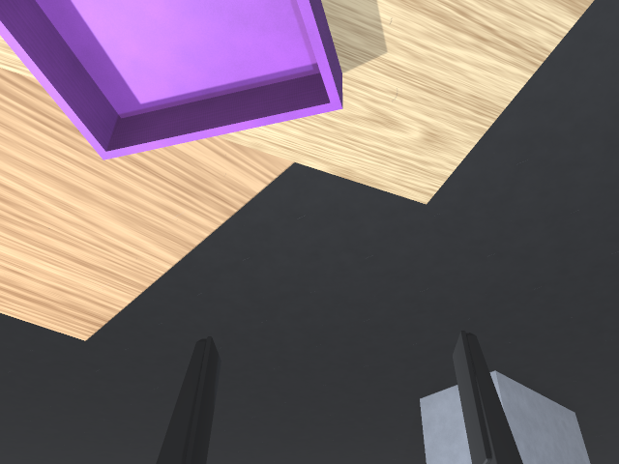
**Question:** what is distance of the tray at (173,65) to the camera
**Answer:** In camera coordinates, the tray at (173,65) has a depth of 0.341 metres.

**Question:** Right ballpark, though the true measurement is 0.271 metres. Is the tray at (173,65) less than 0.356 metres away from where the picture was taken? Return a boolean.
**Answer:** True

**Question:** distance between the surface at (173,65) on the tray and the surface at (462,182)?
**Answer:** The segment joining the surface at (173,65) on the tray and the surface at (462,182) has a length of 0.885 metres.

